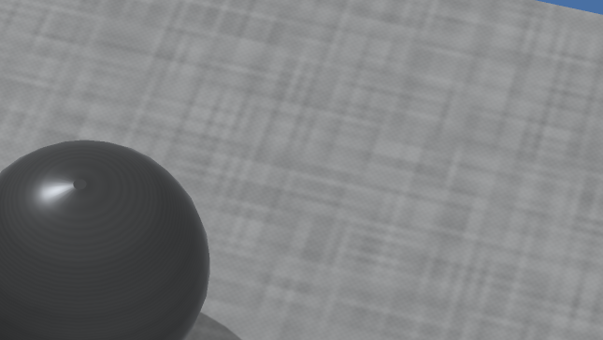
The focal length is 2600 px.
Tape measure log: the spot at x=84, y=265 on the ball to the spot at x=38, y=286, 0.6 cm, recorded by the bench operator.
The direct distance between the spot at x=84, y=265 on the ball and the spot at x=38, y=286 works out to 0.6 cm.
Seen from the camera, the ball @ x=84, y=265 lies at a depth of 30.3 cm.
